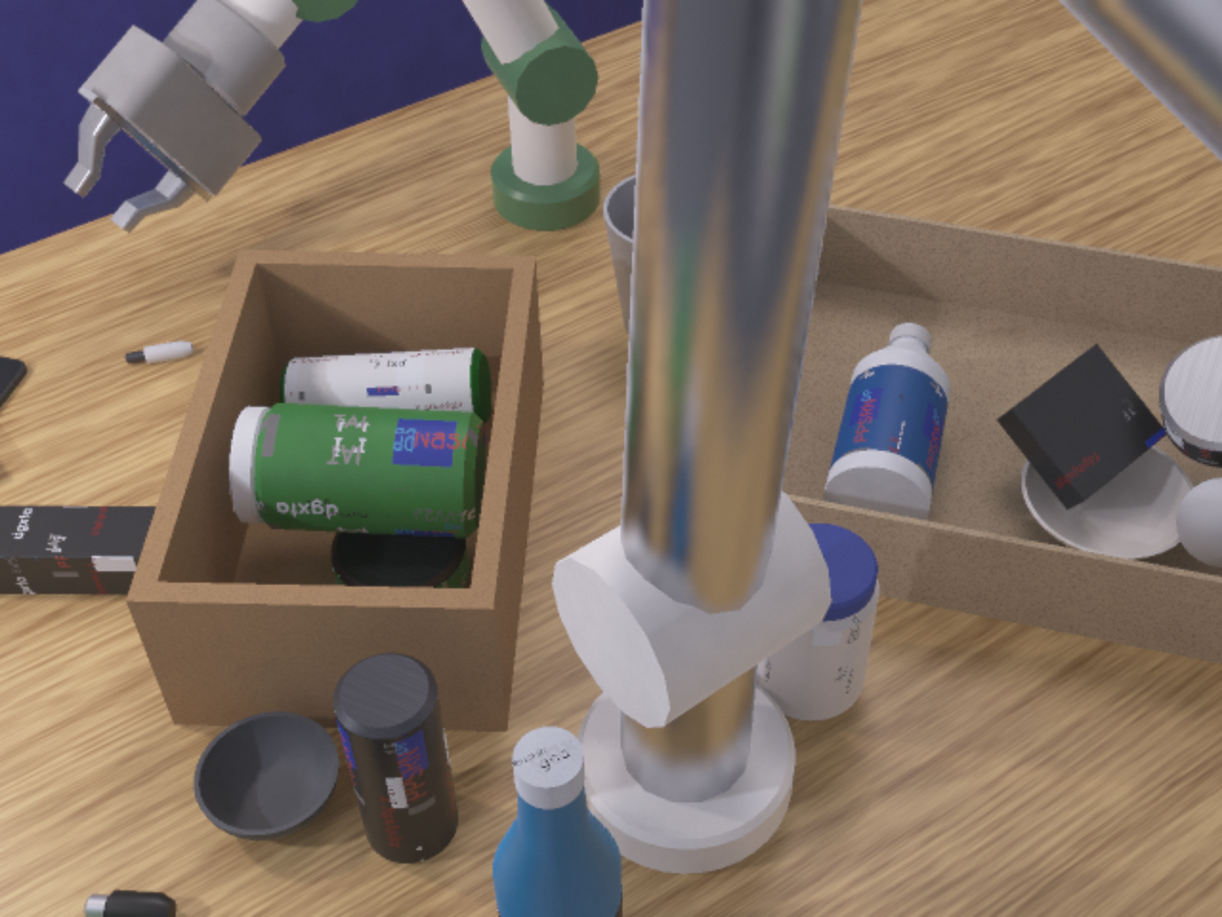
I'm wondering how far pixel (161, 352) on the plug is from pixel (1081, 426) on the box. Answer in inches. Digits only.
25.9
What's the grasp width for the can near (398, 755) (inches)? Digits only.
2
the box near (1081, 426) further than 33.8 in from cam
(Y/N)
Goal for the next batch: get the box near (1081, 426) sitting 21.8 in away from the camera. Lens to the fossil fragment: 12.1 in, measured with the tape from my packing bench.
Y.
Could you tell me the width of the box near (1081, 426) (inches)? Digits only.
3.4
